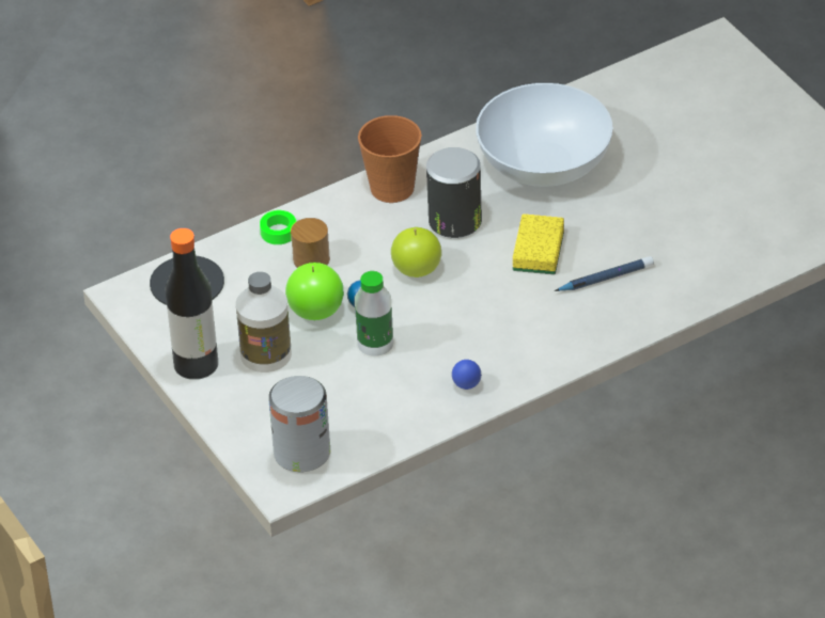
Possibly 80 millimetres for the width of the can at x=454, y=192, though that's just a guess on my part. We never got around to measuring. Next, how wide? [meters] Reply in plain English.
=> 0.07m, roughly.
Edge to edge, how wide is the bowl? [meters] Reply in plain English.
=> Close to 0.19m.
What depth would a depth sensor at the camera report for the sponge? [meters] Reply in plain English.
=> It's 4.67m away.
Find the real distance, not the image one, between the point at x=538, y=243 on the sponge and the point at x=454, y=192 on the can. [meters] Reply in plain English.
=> approx 0.13m
